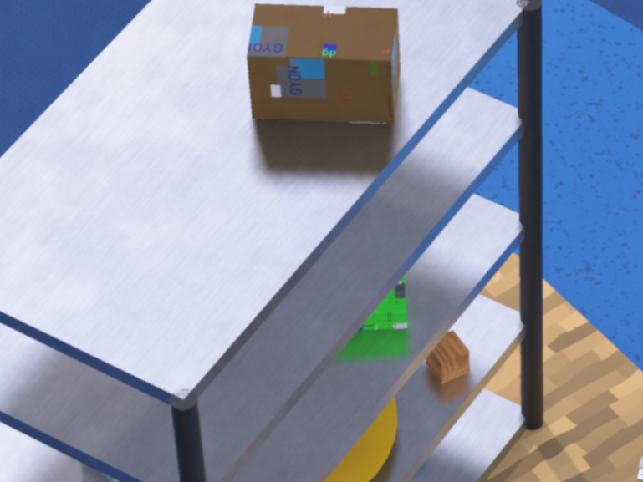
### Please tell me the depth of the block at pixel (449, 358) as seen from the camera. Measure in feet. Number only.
10.9

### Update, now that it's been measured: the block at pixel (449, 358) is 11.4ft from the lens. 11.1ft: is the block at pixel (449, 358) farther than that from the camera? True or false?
True.

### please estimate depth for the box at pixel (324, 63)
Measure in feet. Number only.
10.2

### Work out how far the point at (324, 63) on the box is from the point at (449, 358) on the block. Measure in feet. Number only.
1.5

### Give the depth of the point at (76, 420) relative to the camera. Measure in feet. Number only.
10.2

